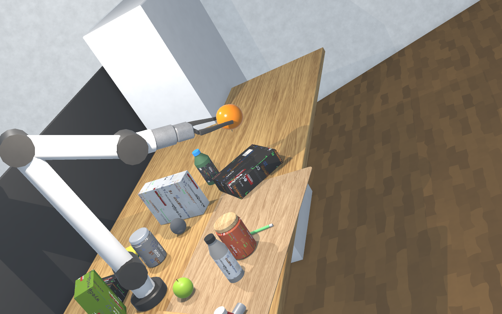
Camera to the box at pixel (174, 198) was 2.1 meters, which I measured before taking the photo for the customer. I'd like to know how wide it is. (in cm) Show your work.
Depth = 210.0 cm (from the question)
Edge pixels: (147, 207), (201, 190)
Size in the image = sqrt((201 - 147)**2 + (207 - 190)**2) = 57 px
Focal length ~ 580 px
True size = depth * size in the image / focal length = 210.0 * 57 / 580 = 20.6 cm
